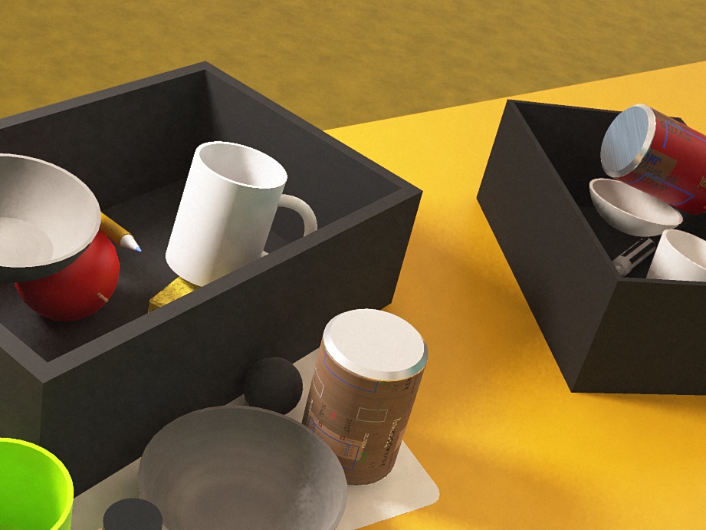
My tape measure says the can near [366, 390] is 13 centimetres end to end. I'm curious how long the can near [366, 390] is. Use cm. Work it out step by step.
Actual span = 13.0 cm (as stated)
No estimate is needed, so the answer is 13.0 cm.
